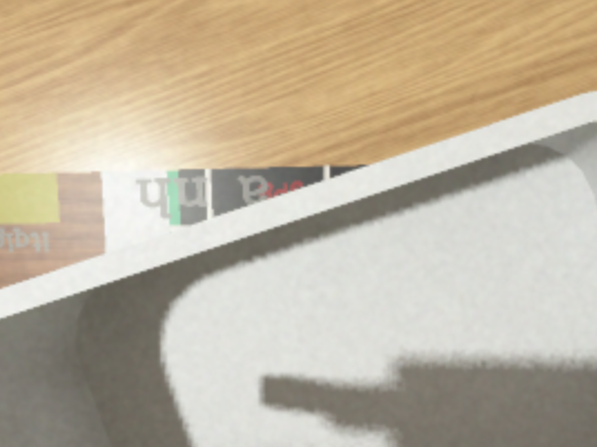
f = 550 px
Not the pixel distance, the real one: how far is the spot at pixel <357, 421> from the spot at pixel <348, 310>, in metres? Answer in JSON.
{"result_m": 0.045}
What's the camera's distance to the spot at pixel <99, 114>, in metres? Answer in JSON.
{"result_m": 0.226}
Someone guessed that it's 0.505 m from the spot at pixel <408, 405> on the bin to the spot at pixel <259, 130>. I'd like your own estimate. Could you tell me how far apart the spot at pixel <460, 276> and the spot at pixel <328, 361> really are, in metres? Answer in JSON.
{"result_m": 0.062}
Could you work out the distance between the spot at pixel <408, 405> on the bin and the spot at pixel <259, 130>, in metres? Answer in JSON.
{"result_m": 0.124}
